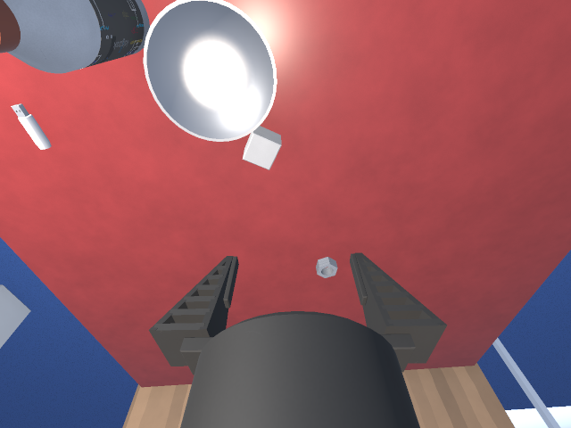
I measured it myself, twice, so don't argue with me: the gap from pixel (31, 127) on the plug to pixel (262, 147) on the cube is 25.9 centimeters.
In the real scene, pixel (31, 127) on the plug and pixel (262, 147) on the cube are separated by 25.9 centimeters, point to point.
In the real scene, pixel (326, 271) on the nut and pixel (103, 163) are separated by 36.9 centimeters, point to point.
